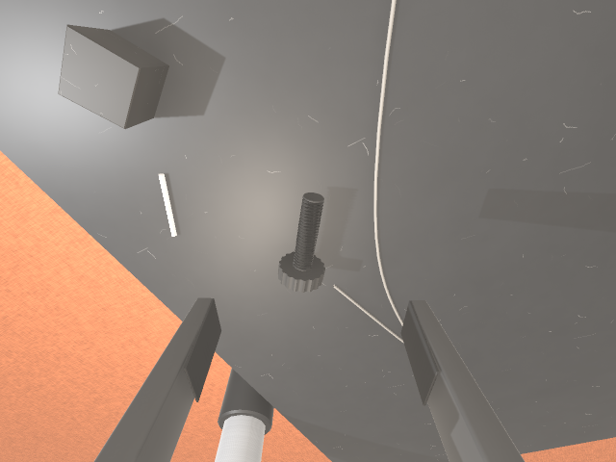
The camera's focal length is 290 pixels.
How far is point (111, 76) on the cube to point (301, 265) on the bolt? 0.207m
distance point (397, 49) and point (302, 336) The distance is about 0.336m.
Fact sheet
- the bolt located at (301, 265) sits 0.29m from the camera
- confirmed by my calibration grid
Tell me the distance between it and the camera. 0.29m from the camera.
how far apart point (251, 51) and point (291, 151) I get 0.083m.
